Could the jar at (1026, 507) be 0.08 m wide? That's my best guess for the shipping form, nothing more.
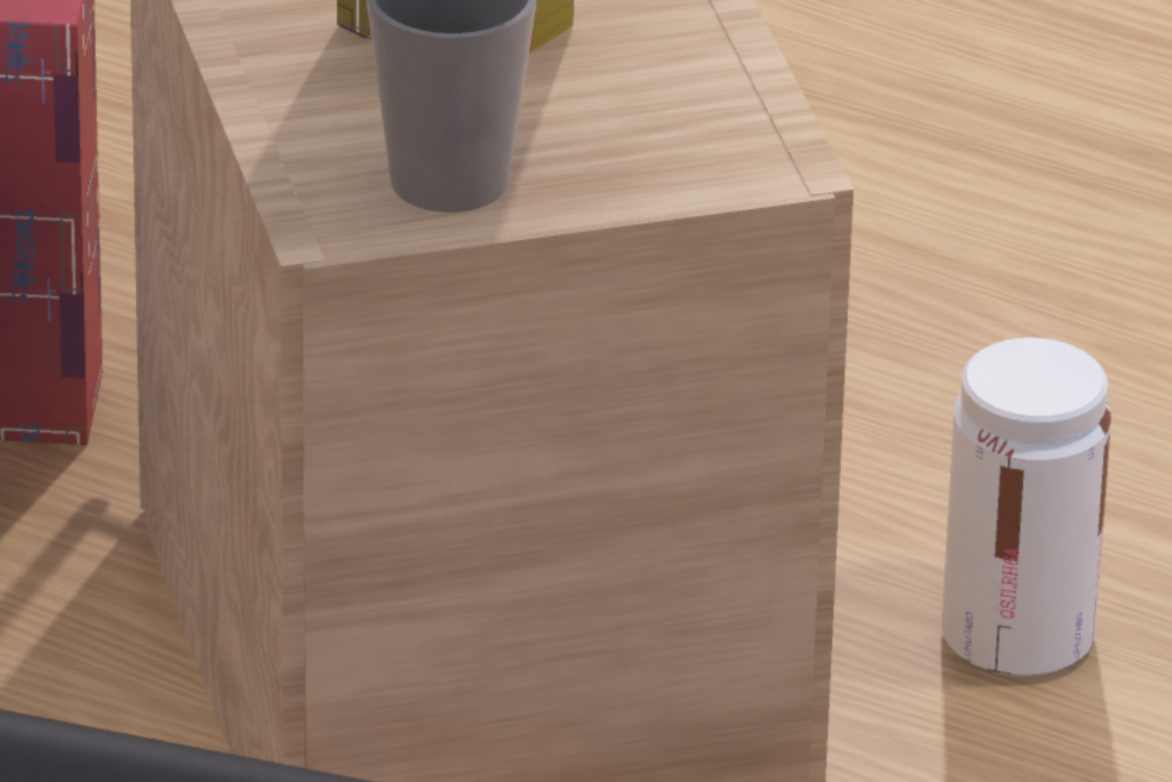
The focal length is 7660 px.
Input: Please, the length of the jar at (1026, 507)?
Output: 0.15 m
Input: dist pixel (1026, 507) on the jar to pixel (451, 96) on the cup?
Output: 0.4 m
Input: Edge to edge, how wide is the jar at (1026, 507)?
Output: 0.07 m
